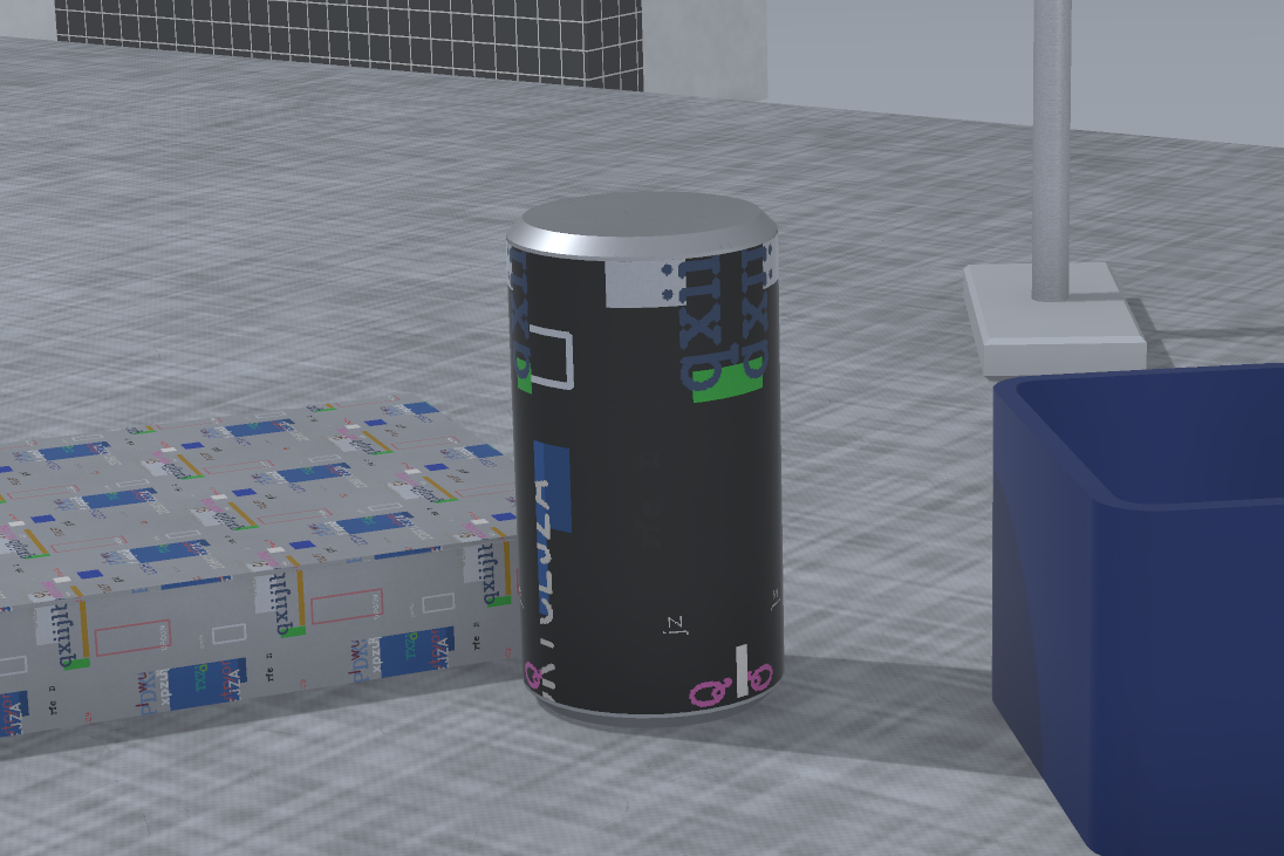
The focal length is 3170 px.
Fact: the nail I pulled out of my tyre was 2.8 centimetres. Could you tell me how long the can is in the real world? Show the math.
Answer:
Depth ≈ 77.6 cm
Opposite edges: (640, 192), (657, 727)
Span in the image = √((657 − 640)² + (727 − 192)²) = 535 px
Physical span = depth × span in the image / focal length = 77.6 × 535 / 3170 = 13.1 cm
